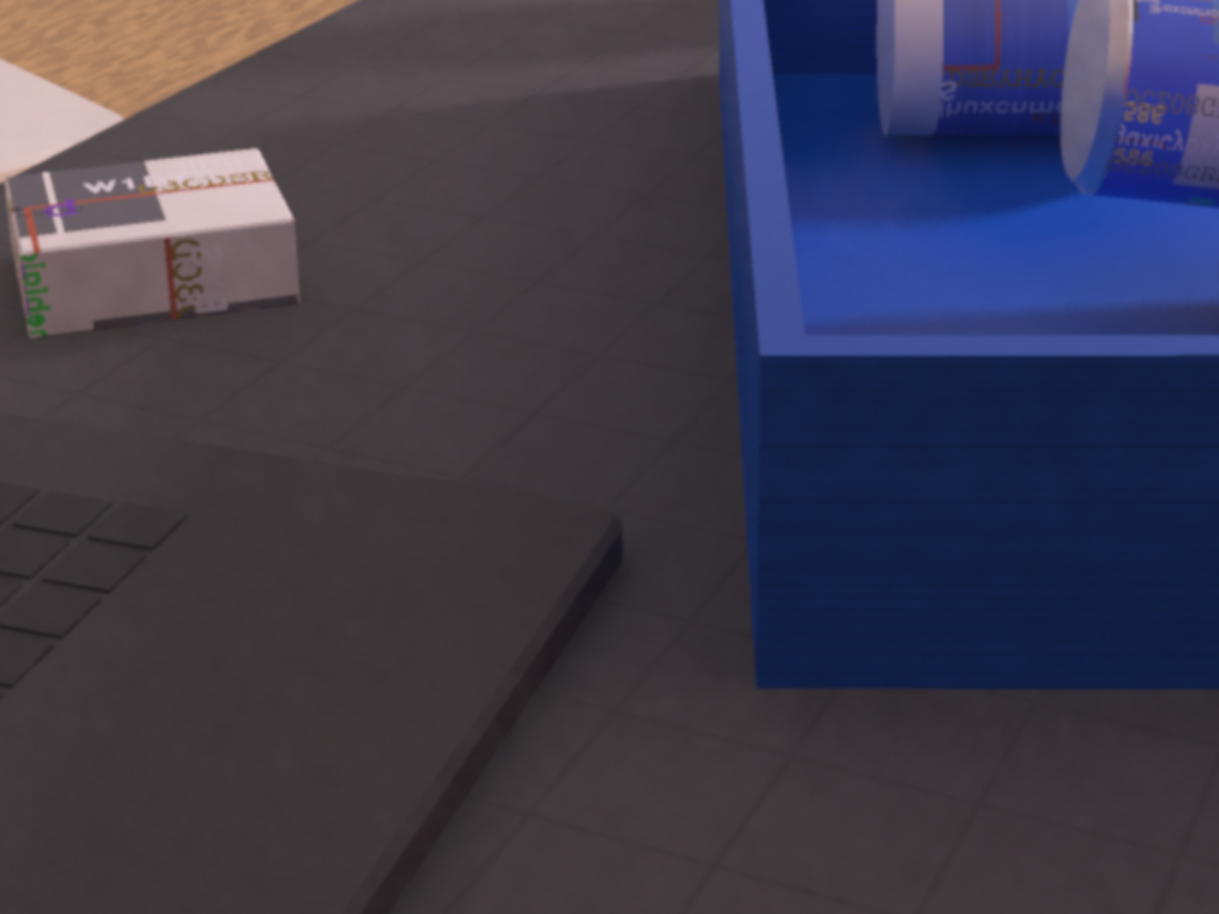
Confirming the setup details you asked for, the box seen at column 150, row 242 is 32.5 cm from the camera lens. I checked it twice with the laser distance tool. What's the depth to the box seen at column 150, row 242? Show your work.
Depth ≈ 32.5 cm (as stated)
So the depth is 32.5 cm.
